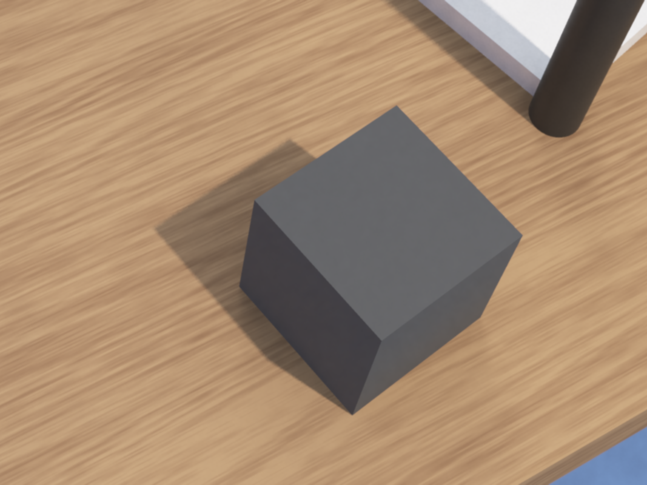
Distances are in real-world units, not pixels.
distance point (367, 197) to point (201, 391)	7 cm.
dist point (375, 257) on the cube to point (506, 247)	3 cm.
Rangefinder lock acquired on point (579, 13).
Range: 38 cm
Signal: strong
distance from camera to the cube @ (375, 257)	34 cm.
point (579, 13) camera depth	38 cm.
